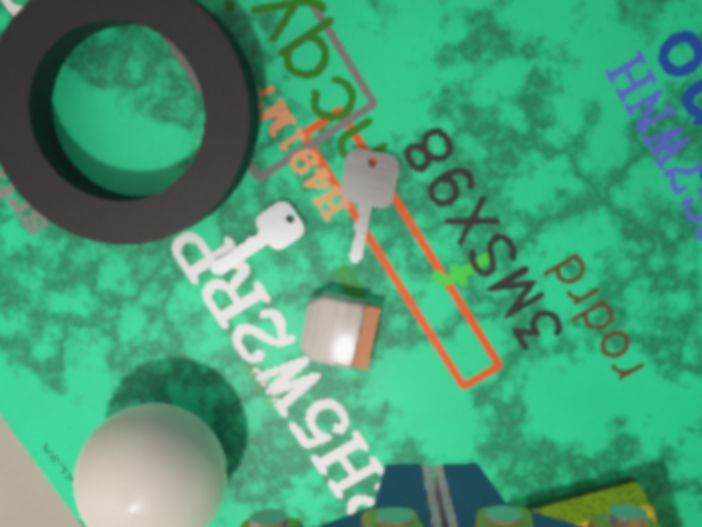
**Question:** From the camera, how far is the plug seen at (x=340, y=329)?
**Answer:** 38.5 cm.

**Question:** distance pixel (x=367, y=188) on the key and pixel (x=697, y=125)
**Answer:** 14.8 cm.

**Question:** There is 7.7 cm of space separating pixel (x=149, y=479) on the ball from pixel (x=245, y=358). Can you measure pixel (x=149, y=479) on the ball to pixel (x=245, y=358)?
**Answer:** 7.7 cm.

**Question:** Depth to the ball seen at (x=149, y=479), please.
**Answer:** 35.1 cm.

